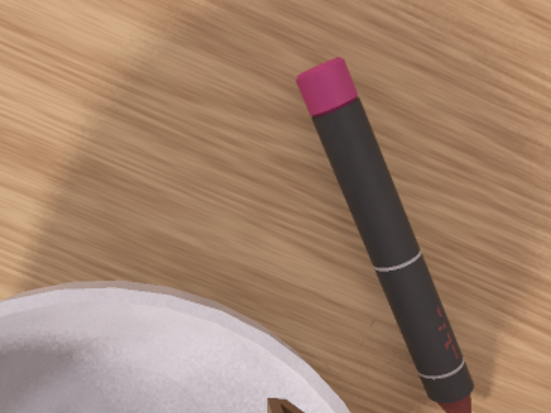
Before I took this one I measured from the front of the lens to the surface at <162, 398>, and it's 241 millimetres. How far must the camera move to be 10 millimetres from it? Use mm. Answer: That comes to 231 millimetres.
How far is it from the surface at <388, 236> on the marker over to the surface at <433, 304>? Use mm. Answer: It comes to 33 millimetres.
